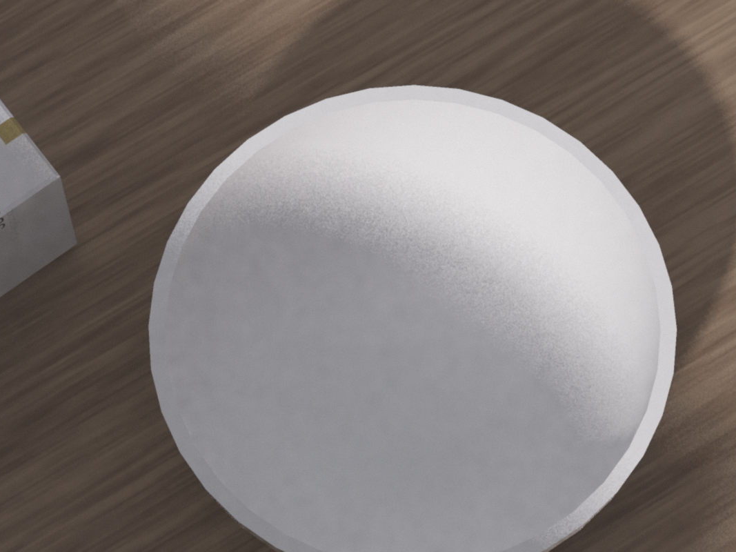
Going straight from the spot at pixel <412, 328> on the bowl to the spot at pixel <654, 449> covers 0.053 metres.
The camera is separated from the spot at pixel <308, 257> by 0.683 metres.
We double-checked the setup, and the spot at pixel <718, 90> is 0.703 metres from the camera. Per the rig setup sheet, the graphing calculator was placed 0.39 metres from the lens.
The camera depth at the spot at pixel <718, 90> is 0.703 metres.
